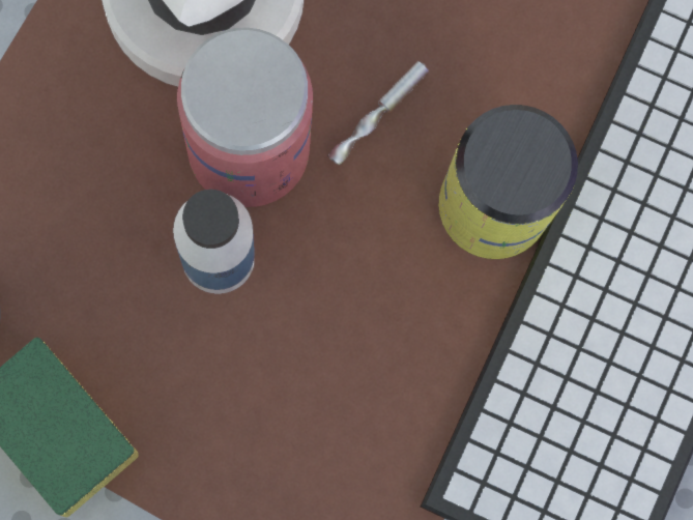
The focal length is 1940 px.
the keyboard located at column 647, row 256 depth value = 115 cm
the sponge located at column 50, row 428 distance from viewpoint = 109.9 cm
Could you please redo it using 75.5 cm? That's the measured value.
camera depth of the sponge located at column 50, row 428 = 75.5 cm
